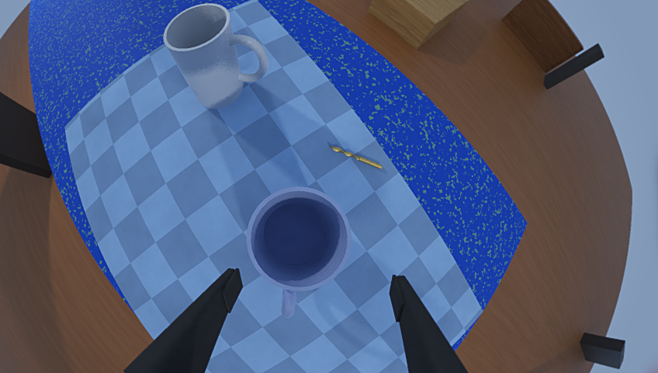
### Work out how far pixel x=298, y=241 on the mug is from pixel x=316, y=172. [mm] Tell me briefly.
The vector from pixel x=298, y=241 on the mug to pixel x=316, y=172 has a length of 81 millimeters.

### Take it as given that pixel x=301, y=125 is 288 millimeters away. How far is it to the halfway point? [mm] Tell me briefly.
Going by the figure you gave, it's 144 millimeters.

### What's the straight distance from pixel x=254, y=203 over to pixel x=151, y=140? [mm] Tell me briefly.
In the real scene, pixel x=254, y=203 and pixel x=151, y=140 are separated by 164 millimeters, point to point.

